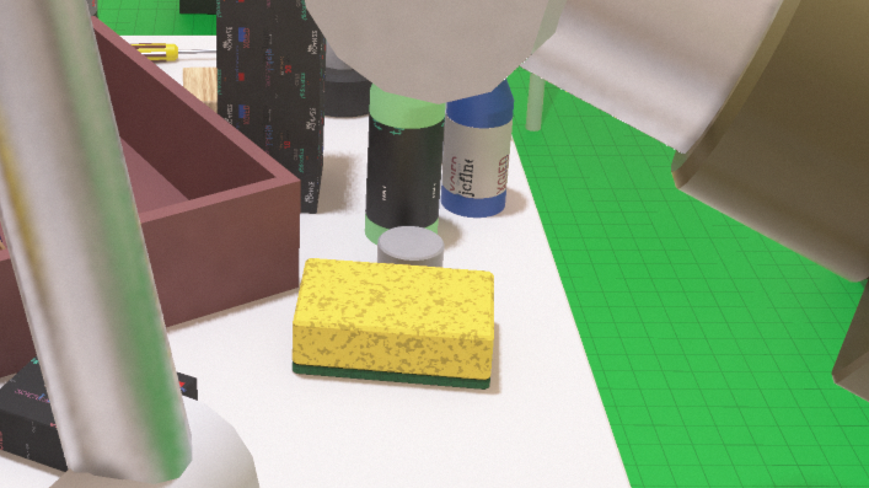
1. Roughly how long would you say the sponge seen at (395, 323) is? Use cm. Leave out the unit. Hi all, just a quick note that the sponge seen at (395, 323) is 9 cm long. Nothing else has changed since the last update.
9
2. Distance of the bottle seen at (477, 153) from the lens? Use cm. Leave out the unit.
82.9
